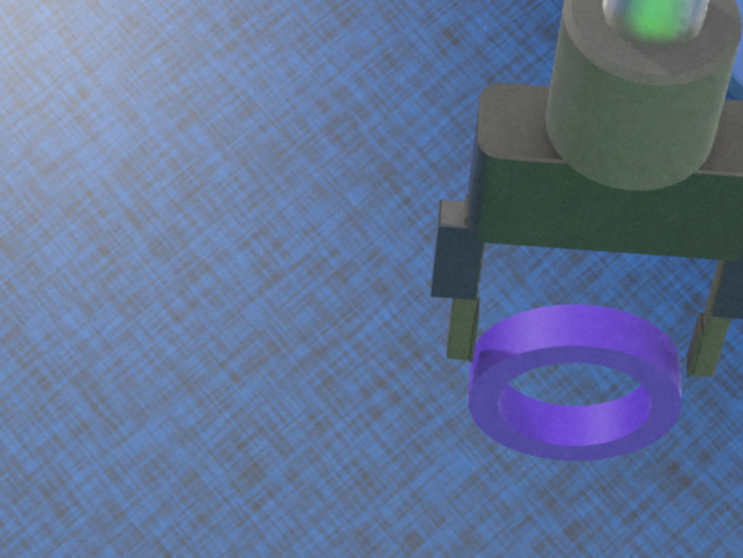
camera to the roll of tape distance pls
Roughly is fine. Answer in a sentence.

The scene depth at the roll of tape is 106 centimetres.

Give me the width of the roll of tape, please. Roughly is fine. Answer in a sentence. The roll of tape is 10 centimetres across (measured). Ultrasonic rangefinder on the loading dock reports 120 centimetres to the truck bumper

The width across the roll of tape works out to 10 centimetres.

